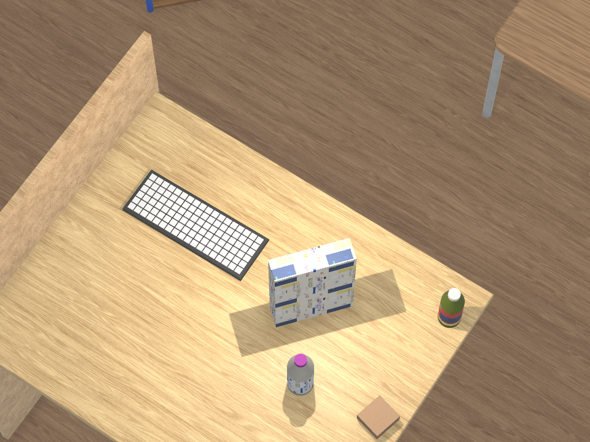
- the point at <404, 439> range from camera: 5.3 m
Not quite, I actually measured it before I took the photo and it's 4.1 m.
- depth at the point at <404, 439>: 4.1 m
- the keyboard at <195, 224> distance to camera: 3.6 m
